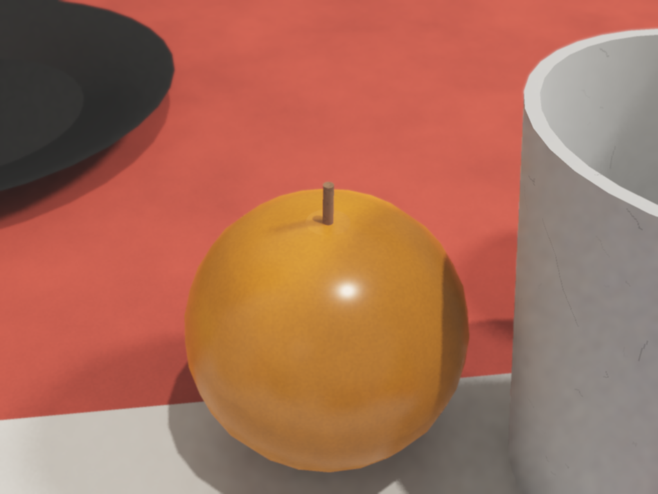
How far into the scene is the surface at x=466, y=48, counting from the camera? 42 centimetres
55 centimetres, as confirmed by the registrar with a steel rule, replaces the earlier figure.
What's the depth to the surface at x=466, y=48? 55 centimetres
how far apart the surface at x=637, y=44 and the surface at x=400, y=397 12 centimetres
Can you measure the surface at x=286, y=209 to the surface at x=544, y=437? 10 centimetres
